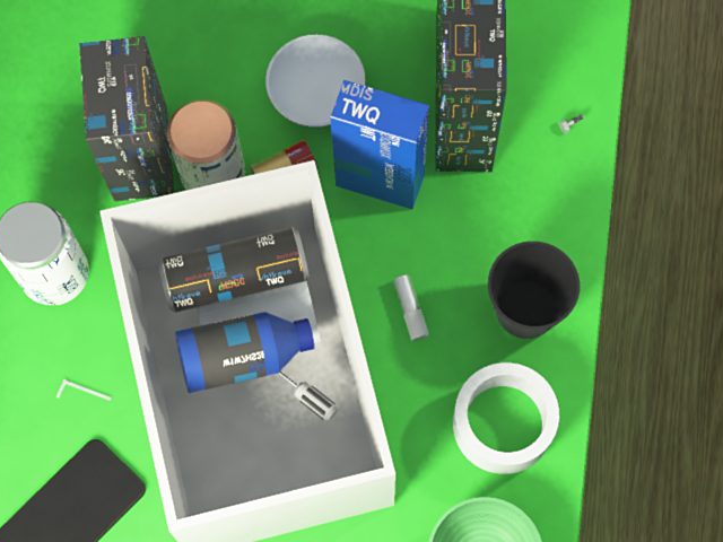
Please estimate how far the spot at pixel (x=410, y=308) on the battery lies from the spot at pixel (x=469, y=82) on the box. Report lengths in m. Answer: It's about 0.25 m.
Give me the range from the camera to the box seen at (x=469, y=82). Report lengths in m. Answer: That's 1.51 m.
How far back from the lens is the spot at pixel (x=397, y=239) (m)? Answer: About 1.69 m from the camera.
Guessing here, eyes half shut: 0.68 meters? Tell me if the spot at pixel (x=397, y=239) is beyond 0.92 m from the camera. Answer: Yes.
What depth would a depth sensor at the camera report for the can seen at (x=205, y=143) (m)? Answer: Maybe 1.59 m.
